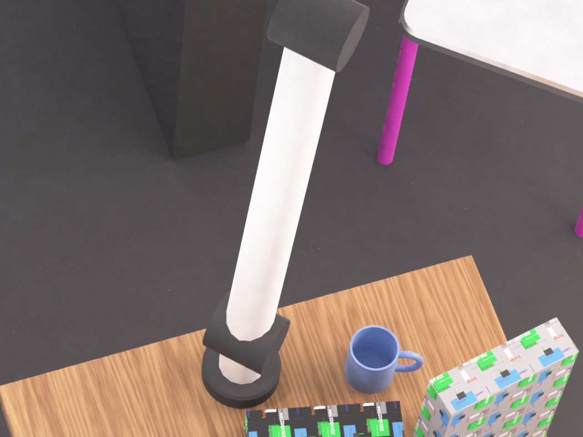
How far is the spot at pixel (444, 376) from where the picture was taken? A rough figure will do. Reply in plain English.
Close to 3.5 m.

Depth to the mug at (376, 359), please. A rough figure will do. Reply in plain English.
That's 3.8 m.

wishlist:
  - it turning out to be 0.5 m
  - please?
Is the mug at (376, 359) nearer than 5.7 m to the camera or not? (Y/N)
Y

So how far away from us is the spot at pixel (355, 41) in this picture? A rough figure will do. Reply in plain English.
I'd say 3.2 m.

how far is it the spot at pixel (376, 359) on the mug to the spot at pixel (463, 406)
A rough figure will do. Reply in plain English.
The distance is about 0.4 m.

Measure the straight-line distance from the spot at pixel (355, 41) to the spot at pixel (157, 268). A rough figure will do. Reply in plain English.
~1.8 m

